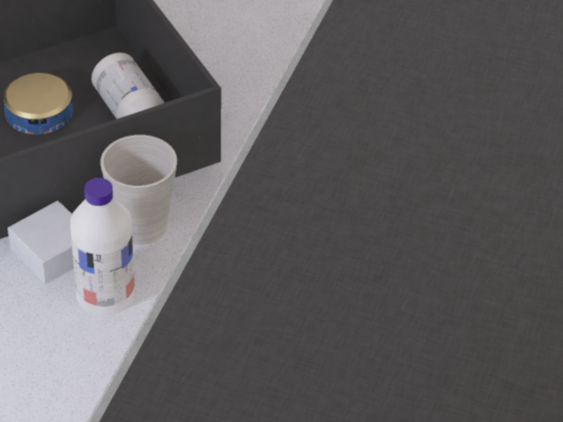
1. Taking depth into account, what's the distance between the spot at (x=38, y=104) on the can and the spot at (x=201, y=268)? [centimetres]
around 86 cm
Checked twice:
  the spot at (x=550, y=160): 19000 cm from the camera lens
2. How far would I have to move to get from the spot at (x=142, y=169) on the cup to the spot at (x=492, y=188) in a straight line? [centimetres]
around 121 cm
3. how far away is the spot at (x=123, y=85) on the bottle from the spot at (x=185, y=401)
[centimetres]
around 77 cm
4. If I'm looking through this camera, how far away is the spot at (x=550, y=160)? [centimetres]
Roughly 304 cm. The 19000 cm figure must have the wrong number or unit.
